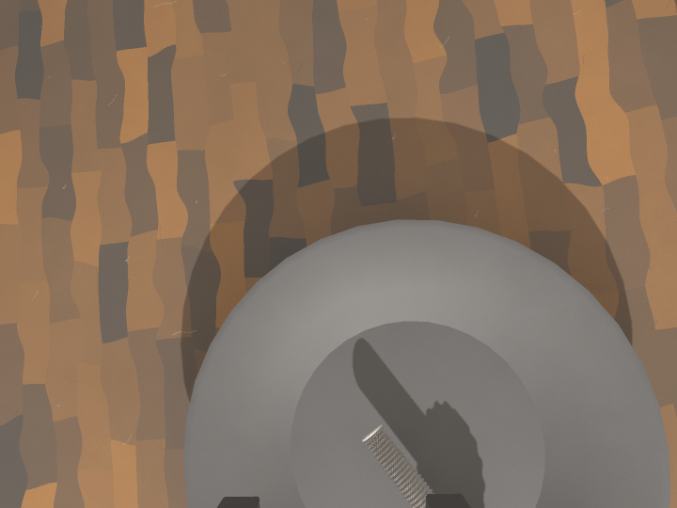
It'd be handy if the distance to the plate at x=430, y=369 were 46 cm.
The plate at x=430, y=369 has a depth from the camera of 24 cm.
